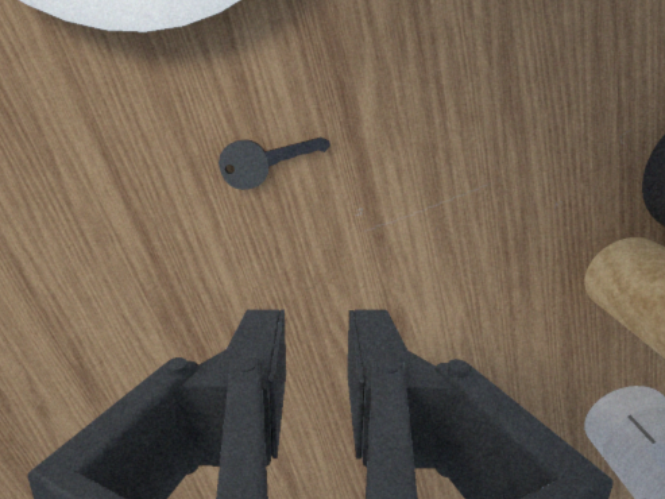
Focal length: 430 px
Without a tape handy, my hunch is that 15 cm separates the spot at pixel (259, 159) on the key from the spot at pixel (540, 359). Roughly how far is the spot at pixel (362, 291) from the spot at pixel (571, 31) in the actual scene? Somewhere around 13.1 cm.
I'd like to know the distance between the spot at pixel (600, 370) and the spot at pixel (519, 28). Approximately 16.9 cm.
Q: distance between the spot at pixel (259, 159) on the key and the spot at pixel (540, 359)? Straight line: 16.8 cm.
